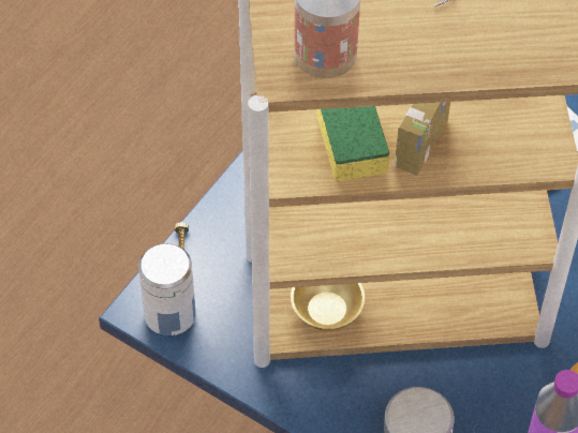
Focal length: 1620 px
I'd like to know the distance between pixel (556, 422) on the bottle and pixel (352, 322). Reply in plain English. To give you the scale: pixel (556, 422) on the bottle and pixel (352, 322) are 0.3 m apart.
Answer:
According to the information above, 0.3 m.
